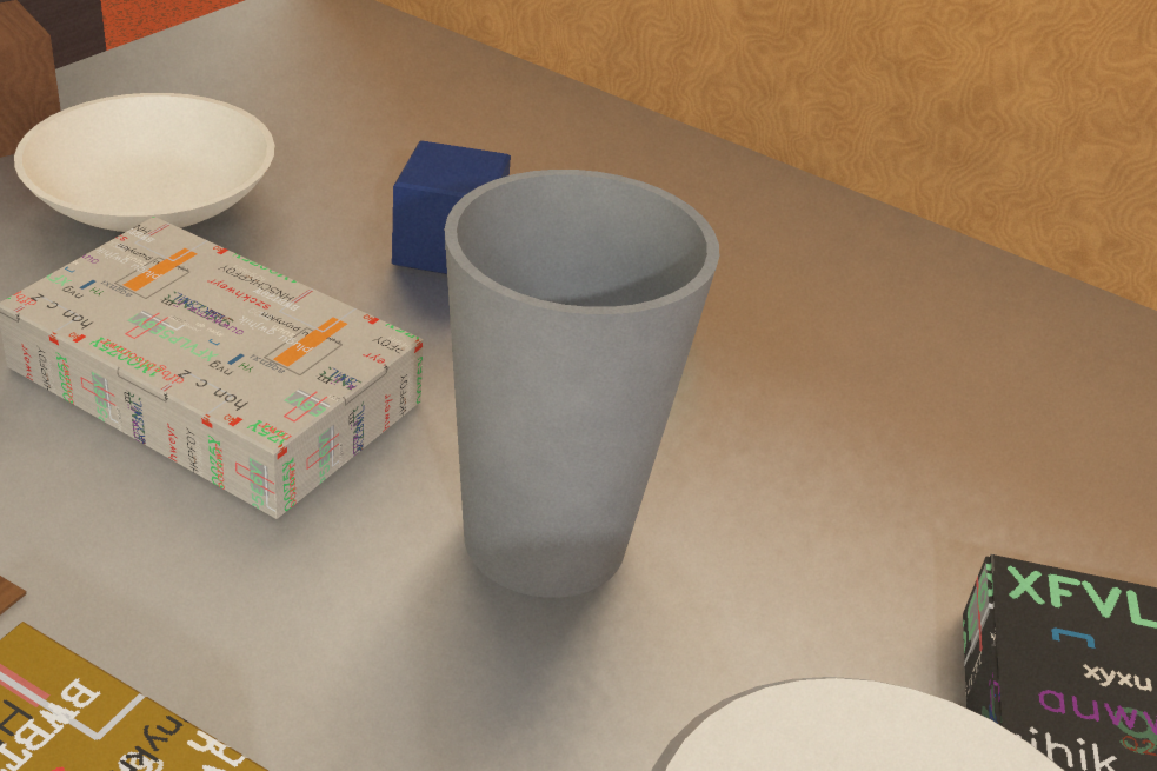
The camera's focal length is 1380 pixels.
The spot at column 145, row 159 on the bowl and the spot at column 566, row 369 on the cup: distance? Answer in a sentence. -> A string stretched from the spot at column 145, row 159 on the bowl to the spot at column 566, row 369 on the cup would measure 29.8 cm.
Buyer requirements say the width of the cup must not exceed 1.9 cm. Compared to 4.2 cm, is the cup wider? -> yes
